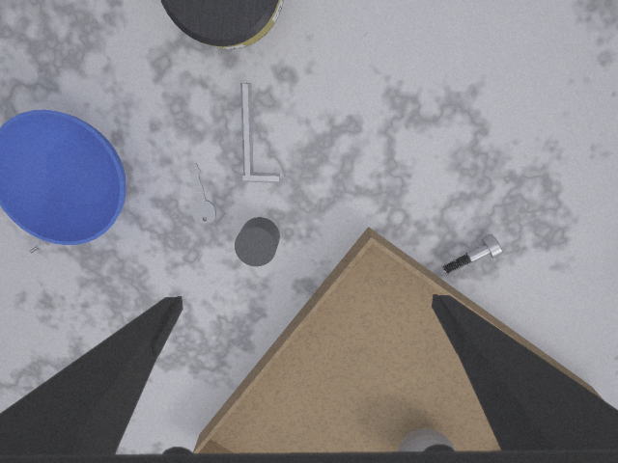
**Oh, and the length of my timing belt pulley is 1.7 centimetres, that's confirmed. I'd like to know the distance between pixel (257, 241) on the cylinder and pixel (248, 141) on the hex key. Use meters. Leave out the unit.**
0.081

